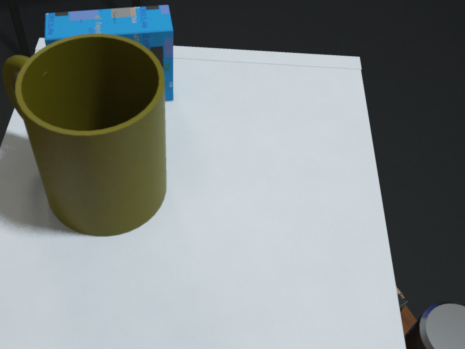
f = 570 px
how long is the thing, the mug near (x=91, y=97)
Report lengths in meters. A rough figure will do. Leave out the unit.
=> 0.12
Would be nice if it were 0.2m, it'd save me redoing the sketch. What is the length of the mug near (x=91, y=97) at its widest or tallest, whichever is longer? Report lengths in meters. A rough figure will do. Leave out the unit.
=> 0.12
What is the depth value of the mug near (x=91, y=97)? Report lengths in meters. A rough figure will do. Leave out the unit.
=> 0.36
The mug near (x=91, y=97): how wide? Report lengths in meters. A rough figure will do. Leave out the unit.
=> 0.08
